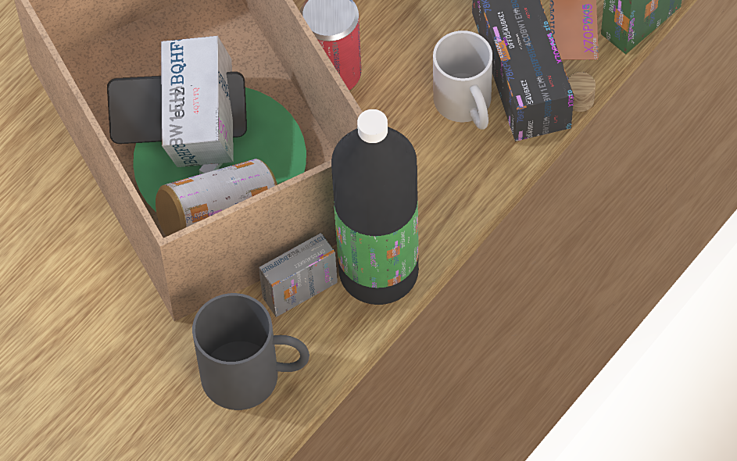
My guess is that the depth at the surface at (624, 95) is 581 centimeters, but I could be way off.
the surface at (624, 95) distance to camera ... 413 centimeters.
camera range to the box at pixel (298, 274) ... 286 centimeters.
